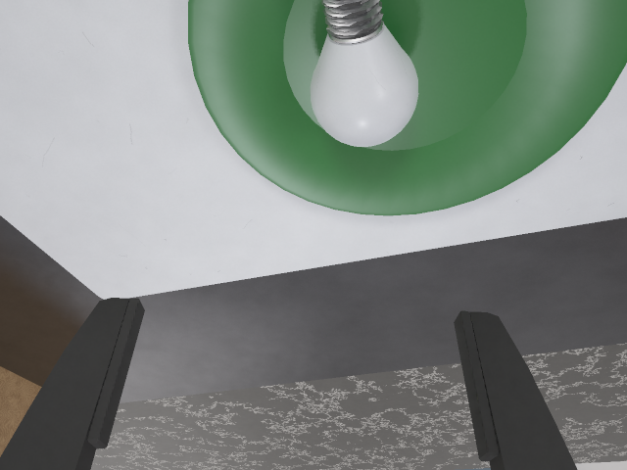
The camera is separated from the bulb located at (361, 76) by 20.8 cm.
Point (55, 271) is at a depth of 43 cm.
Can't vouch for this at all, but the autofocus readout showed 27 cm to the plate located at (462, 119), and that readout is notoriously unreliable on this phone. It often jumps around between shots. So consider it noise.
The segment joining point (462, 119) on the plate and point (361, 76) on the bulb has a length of 9.8 cm.
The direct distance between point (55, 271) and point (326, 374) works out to 32.2 cm.
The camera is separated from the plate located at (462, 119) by 27.8 cm.
